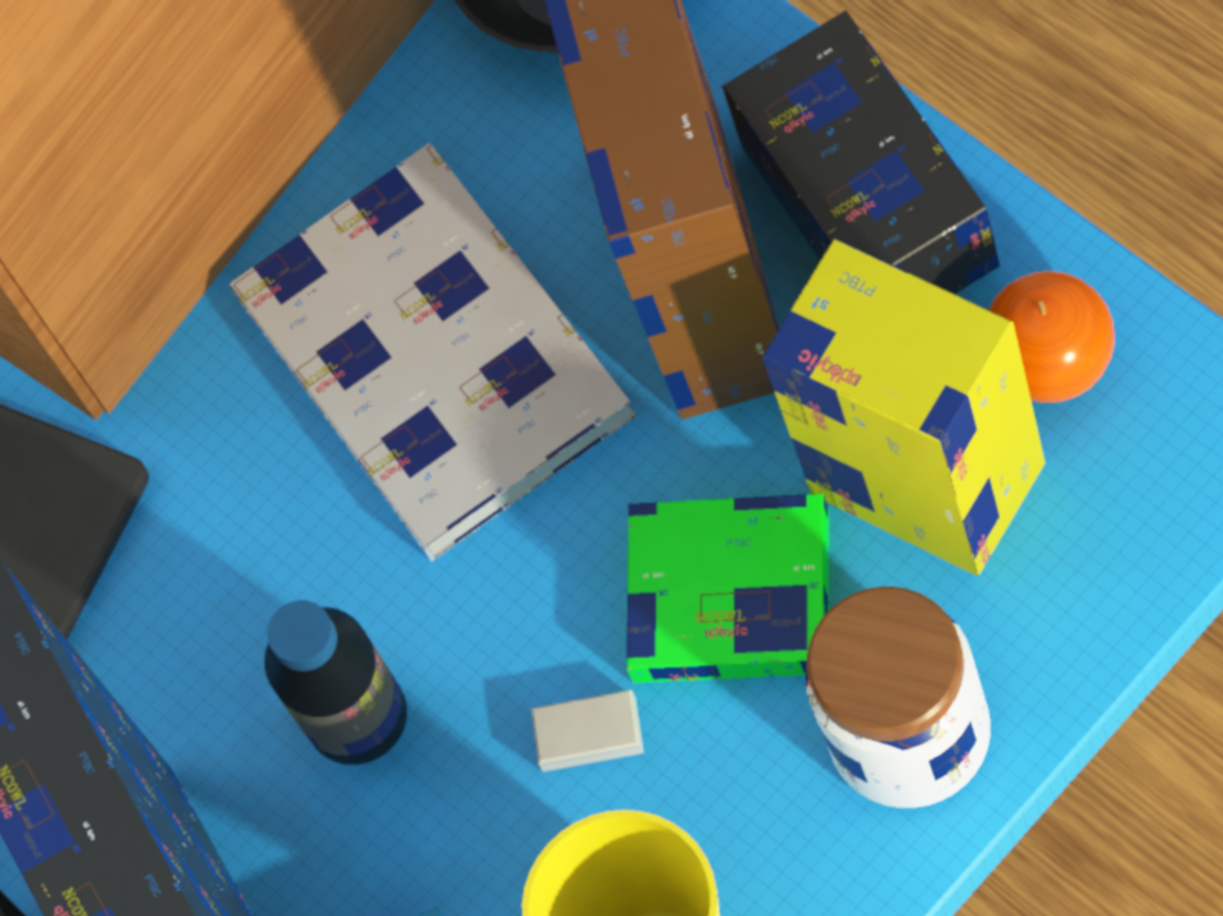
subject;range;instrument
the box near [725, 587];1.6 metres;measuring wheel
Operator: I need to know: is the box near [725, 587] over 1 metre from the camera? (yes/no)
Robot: yes
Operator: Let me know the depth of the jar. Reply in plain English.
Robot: That's 1.51 metres.
